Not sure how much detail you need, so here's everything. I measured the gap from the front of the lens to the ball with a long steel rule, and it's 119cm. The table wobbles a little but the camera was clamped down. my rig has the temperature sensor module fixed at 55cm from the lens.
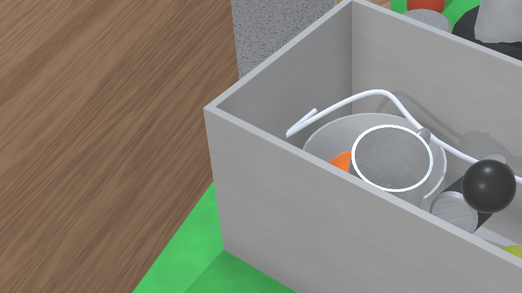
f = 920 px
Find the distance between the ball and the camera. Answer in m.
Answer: Along the camera's viewing axis, the ball is 1.19 m out.
